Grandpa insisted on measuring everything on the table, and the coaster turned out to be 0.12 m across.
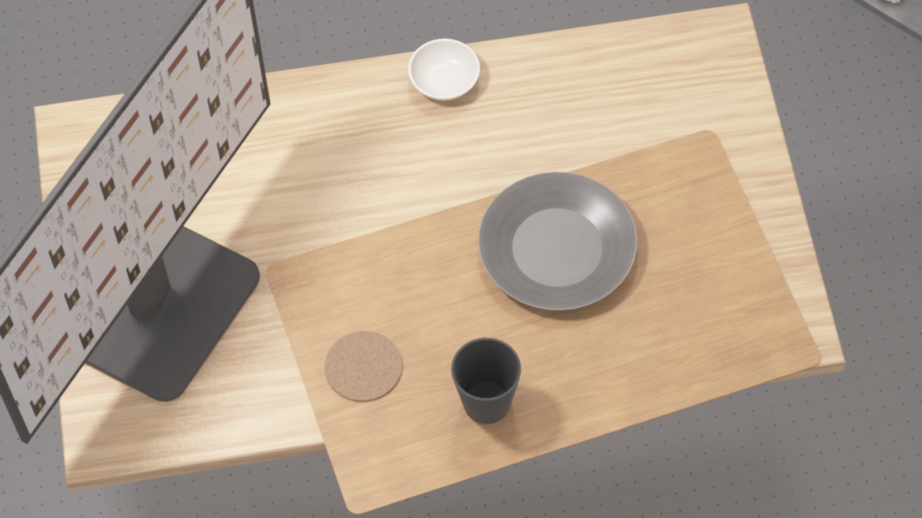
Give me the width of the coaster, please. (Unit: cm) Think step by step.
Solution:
Physical span ≈ 12.0 cm (your figure)
Answer: 12.0 cm
